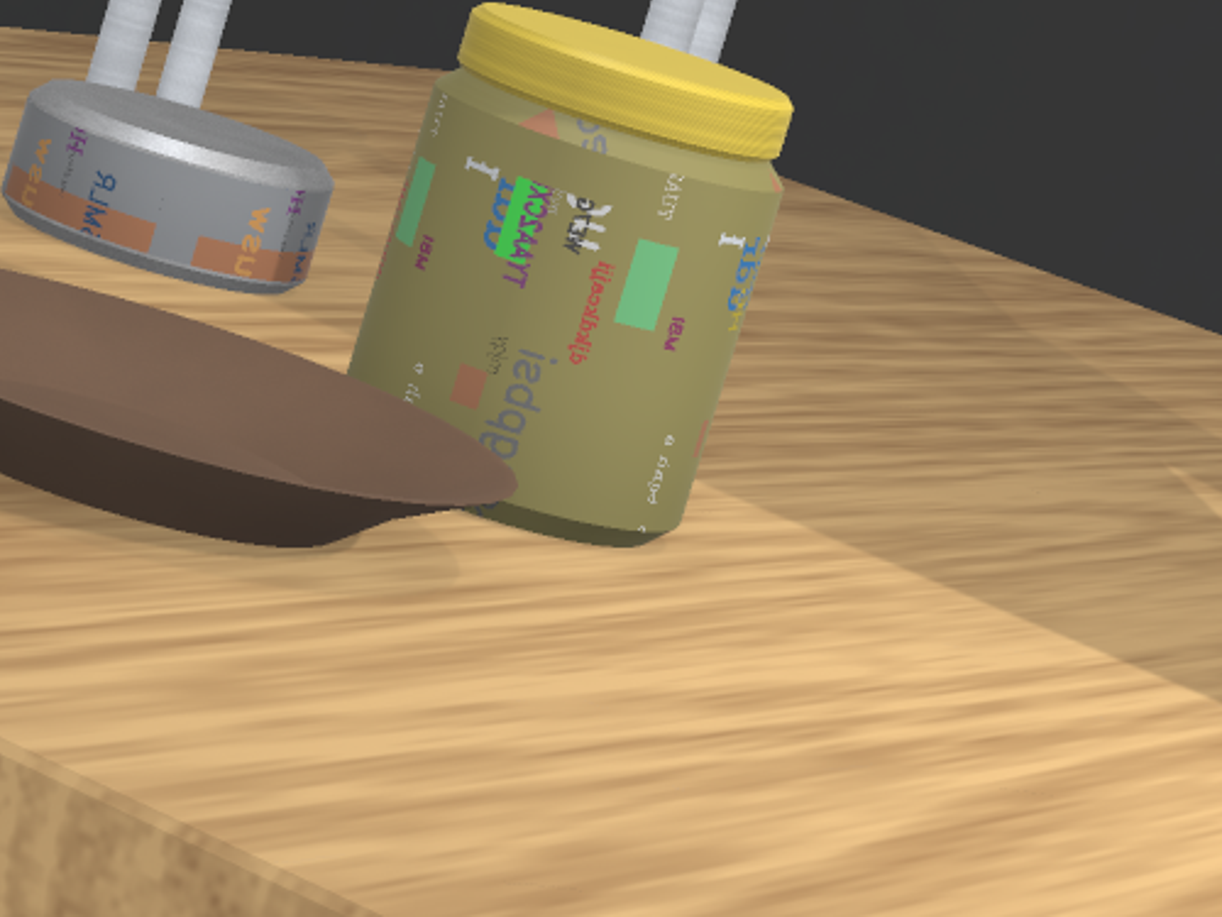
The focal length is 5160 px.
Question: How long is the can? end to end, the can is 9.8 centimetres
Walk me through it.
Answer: Actual span ≈ 9.8 cm (given)
No estimate is needed, so the answer is 9.8 cm.
